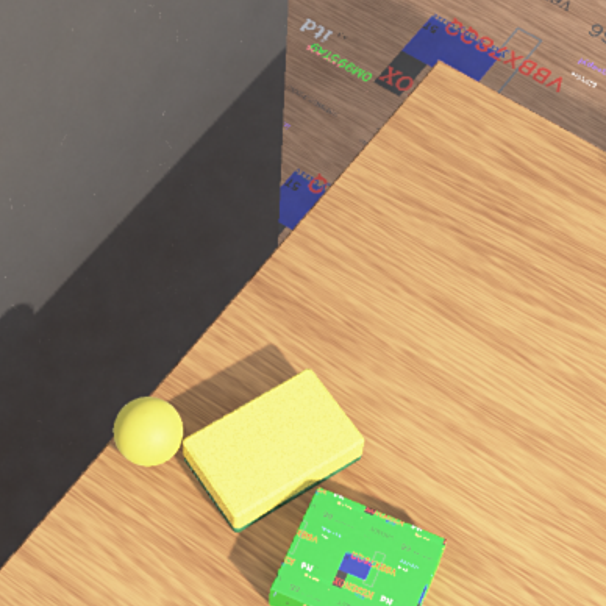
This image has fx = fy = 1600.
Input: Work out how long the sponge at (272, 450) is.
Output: roughly 9.8 centimeters
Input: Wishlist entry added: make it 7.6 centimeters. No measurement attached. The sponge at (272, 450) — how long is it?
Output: roughly 9.8 centimeters
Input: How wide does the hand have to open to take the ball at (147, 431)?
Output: roughly 4.1 centimeters
